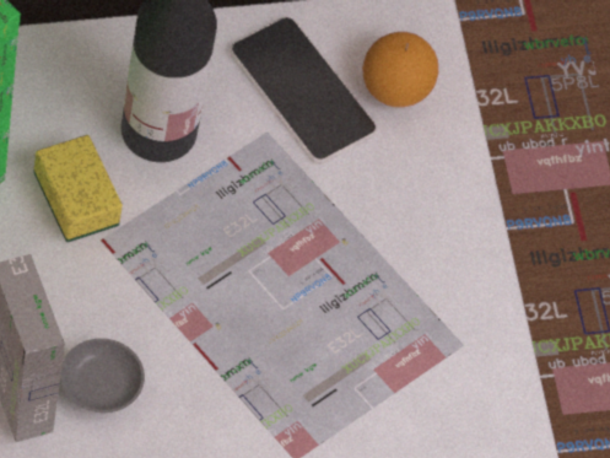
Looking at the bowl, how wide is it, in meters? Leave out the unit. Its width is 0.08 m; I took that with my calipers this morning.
0.08

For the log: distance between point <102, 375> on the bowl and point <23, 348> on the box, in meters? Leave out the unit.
0.21

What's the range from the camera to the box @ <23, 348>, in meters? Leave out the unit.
3.03

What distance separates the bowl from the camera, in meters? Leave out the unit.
3.22

